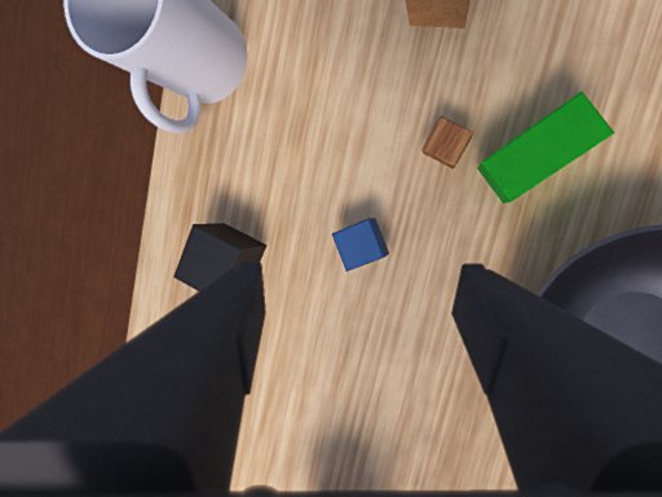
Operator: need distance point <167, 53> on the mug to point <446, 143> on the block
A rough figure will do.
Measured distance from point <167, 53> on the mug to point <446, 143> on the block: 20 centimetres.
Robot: 20 centimetres
